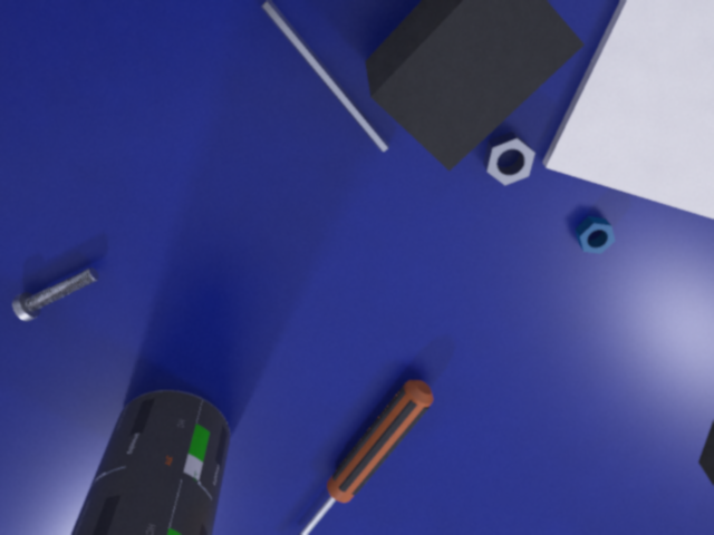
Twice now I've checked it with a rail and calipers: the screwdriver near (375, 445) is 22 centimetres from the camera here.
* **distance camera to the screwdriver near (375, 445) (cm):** 22
